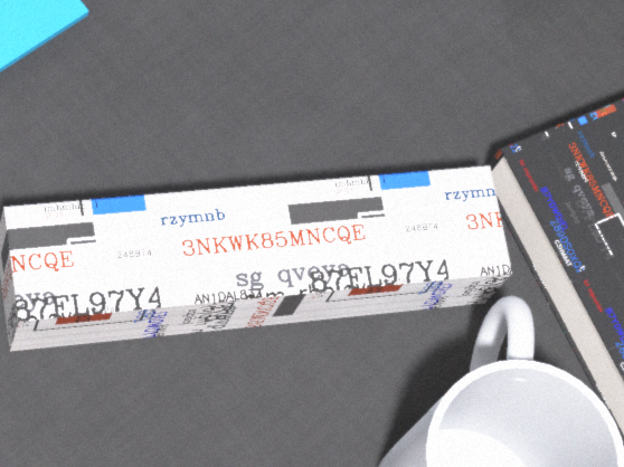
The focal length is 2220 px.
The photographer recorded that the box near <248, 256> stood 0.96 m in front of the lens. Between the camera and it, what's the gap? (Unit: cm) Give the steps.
Depth: about 96.0 cm, as given
So the depth is 96.0 cm.
